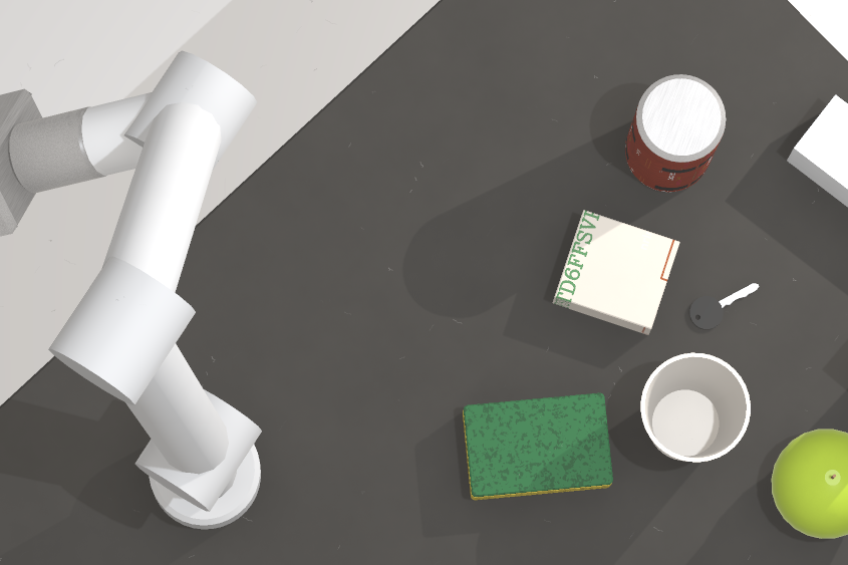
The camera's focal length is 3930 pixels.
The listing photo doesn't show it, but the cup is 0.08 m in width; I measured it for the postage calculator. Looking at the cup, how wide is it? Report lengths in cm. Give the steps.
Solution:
Real span ~ 8.0 cm (your figure)
Answer: 8.0 cm
